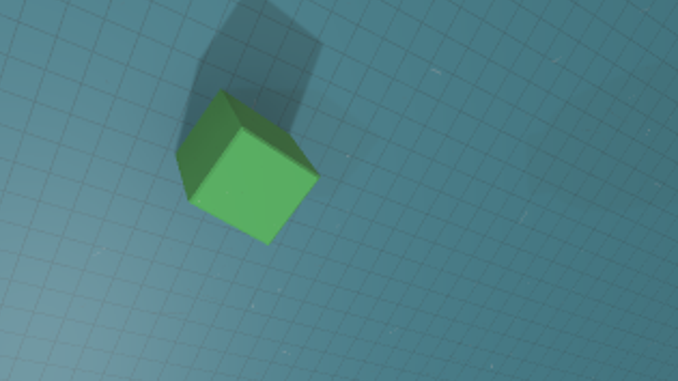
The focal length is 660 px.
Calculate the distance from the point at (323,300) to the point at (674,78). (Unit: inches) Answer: 9.5 in.
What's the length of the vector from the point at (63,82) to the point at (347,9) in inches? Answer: 5.1 in.
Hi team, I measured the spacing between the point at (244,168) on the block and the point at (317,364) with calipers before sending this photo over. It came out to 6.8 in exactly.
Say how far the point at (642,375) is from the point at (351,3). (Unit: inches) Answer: 14.7 in.
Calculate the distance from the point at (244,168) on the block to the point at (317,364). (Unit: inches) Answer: 6.8 in.
